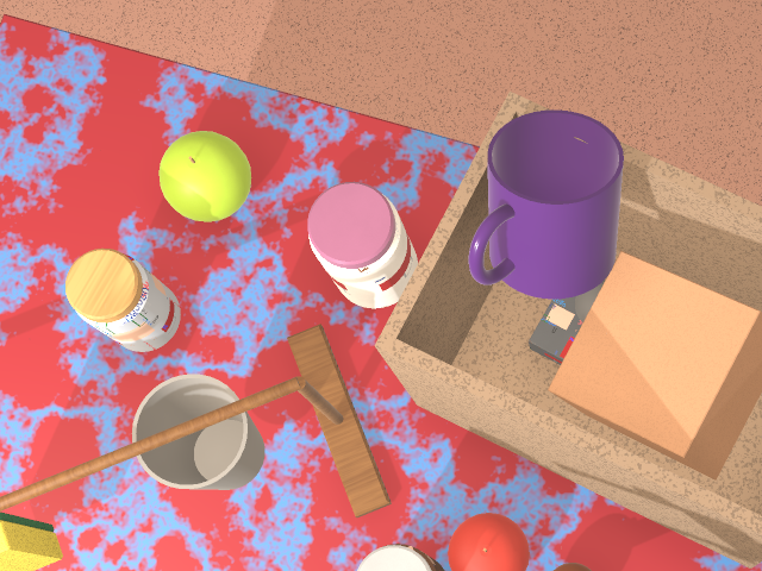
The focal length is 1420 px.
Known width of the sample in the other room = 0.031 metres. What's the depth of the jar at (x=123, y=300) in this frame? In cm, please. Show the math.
Real span ≈ 5.8 cm
Opposite edges: (98, 329), (147, 270)
Apparent span = √((147 − 98)² + (329 − 270)²) = 77 px
Distance from the camera = focal length × real span ÷ apparent span = 1420 × 5.8 ÷ 77 = 107.0 cm
